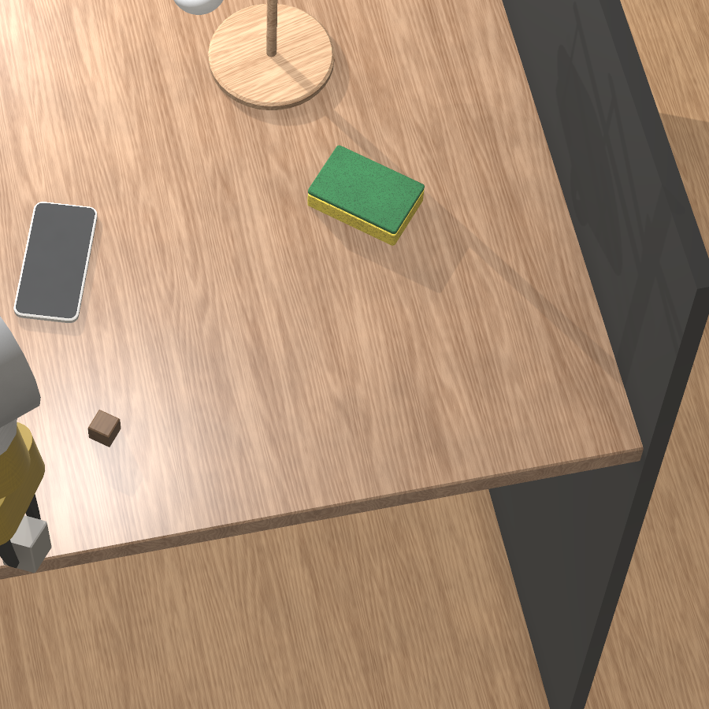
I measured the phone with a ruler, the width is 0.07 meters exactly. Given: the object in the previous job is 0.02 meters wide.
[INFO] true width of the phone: 0.07 meters
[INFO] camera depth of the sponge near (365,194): 2.76 meters
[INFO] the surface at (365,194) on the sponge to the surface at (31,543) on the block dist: 0.66 meters
